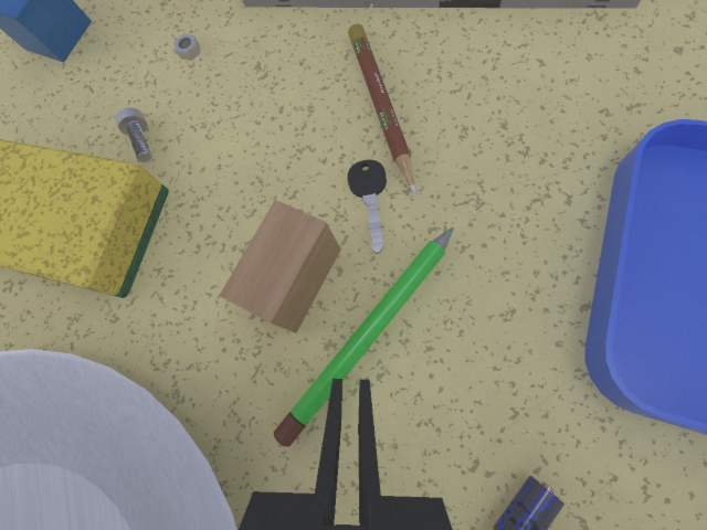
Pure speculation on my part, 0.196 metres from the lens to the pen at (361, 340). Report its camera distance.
0.178 metres.
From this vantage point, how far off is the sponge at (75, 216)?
0.193 metres.
